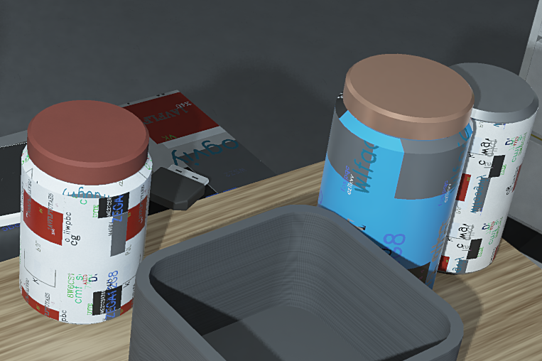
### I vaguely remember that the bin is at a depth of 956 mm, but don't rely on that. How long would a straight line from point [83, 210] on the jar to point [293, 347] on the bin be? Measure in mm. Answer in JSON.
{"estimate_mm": 151}

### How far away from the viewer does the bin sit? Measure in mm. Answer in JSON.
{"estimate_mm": 796}

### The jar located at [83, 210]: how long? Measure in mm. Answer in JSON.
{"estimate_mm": 128}

